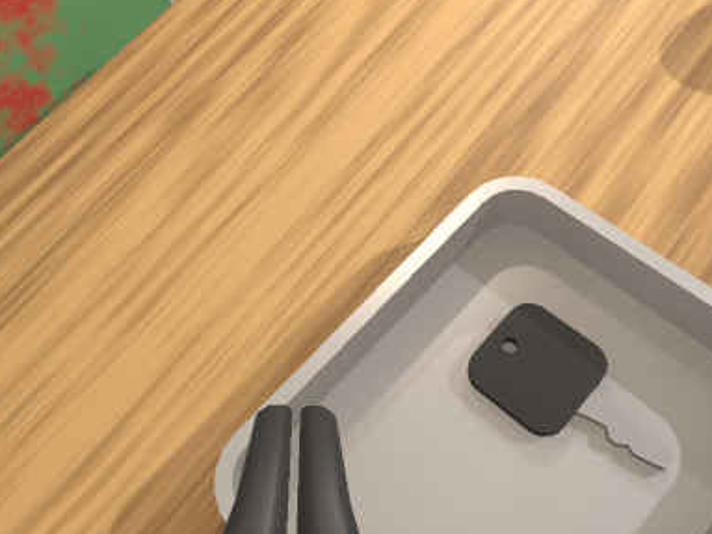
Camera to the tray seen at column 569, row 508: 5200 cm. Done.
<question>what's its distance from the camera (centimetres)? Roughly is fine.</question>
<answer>It looks closer to 17 cm, so I'd double-check that 5200 cm.</answer>
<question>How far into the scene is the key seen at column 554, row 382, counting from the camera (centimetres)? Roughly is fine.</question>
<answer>It's 18 cm away.</answer>
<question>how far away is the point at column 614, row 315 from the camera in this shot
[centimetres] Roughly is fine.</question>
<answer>I'd estimate 19 cm.</answer>
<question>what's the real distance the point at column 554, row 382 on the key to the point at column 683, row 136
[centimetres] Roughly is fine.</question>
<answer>About 9 cm, straight-line.</answer>
